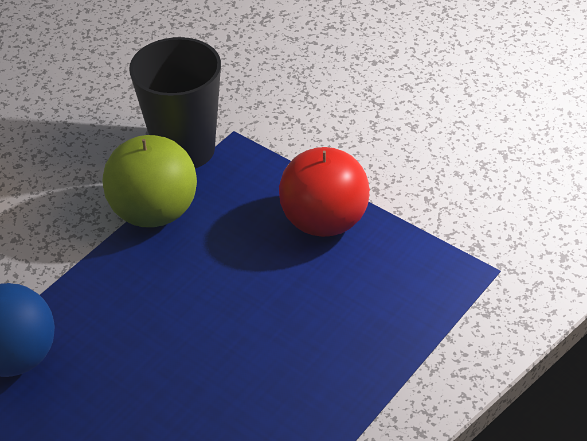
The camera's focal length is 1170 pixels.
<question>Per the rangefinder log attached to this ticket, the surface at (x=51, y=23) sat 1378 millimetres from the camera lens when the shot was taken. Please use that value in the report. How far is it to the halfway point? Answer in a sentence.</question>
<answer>That comes to 689 millimetres.</answer>
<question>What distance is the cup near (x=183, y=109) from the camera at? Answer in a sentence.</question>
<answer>The camera sees the cup near (x=183, y=109) at a depth of 1128 millimetres.</answer>
